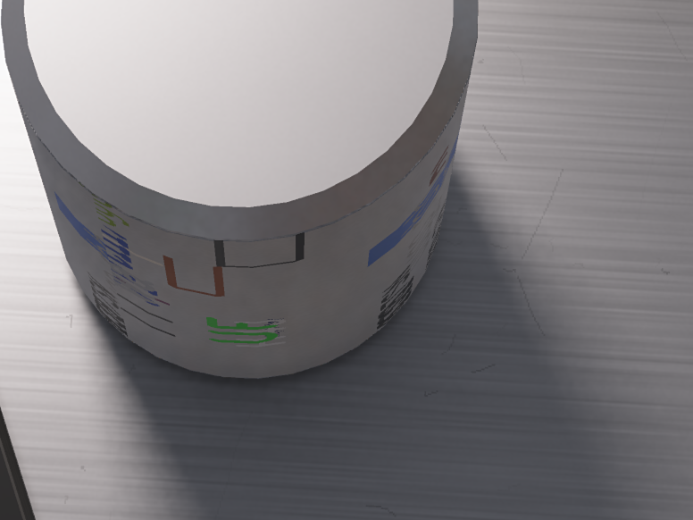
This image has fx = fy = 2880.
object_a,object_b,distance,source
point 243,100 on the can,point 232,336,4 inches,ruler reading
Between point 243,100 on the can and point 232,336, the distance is 4 inches.
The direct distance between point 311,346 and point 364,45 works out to 5 inches.
